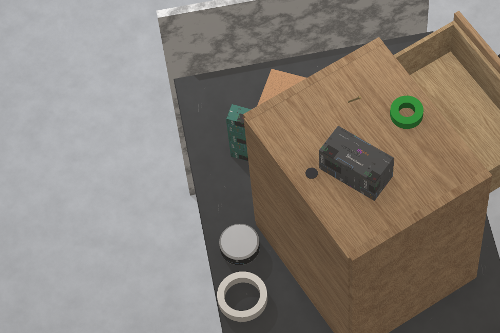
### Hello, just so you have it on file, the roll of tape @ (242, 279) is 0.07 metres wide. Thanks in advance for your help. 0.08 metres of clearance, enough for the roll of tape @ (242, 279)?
Yes

